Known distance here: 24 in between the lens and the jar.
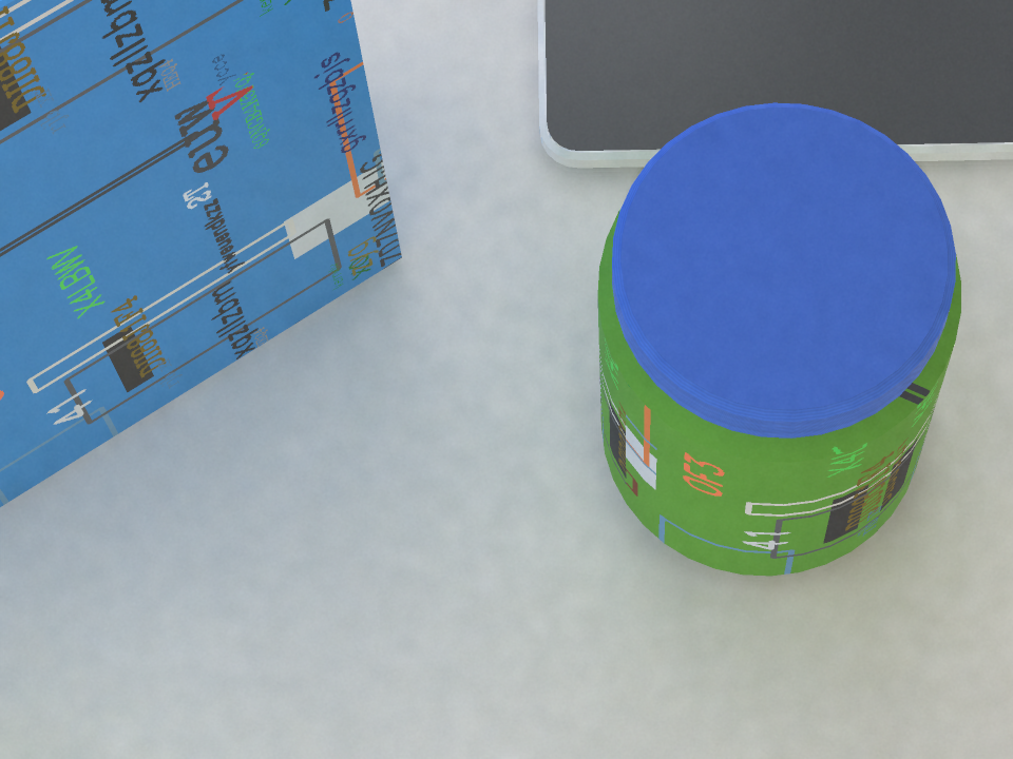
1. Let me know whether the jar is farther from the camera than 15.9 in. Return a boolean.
true
